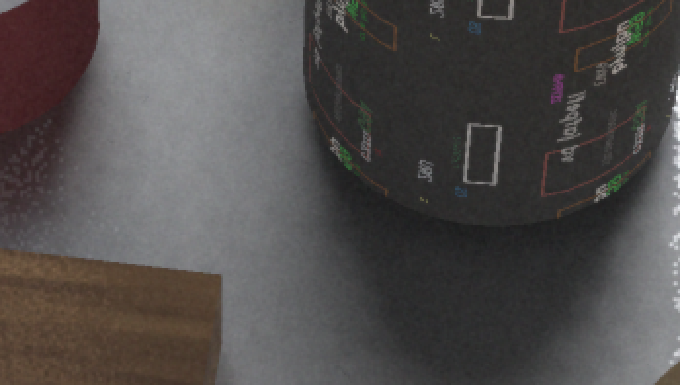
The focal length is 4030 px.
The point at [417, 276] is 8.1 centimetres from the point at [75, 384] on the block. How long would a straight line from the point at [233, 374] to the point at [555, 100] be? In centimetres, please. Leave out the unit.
8.4
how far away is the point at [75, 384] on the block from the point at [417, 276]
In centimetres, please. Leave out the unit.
8.1
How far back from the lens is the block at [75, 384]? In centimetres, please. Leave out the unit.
76.2
